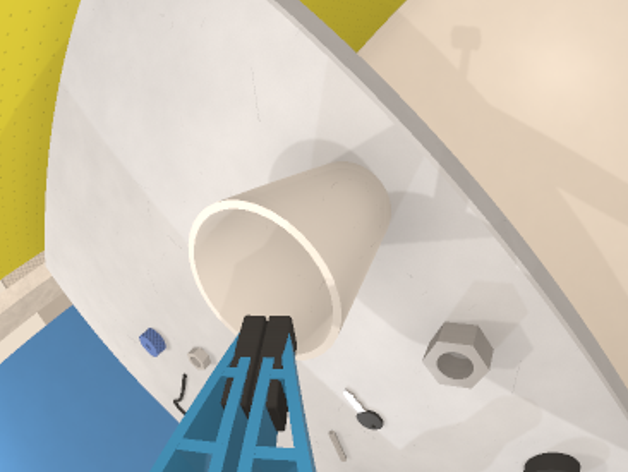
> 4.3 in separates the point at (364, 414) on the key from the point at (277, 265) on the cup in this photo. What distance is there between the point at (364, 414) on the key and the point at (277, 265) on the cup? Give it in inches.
4.3 in
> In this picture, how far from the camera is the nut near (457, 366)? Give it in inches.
around 5.6 in
